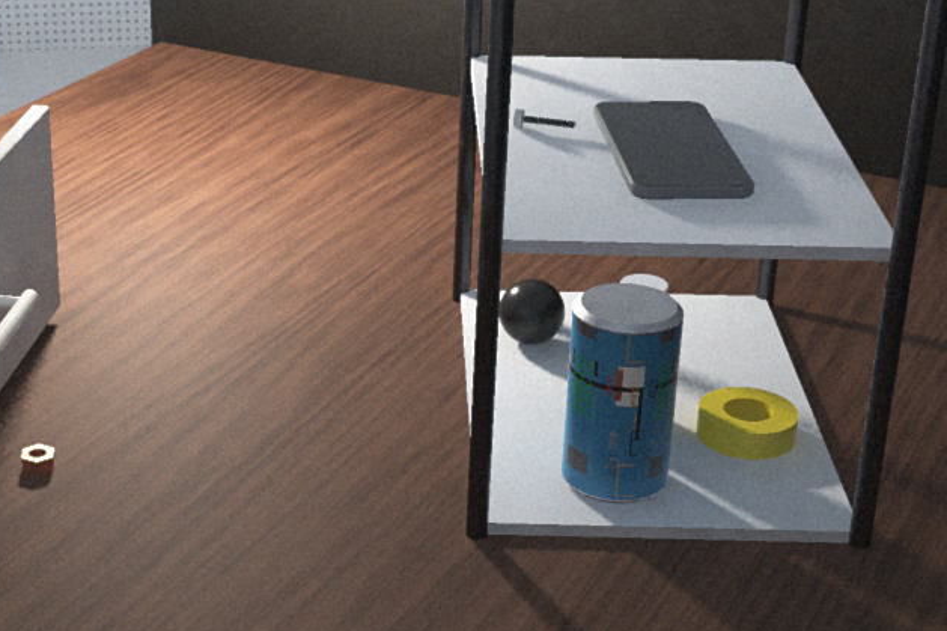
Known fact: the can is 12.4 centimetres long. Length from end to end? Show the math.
Real size ≈ 12.4 cm (your figure)
Answer: 12.4 cm
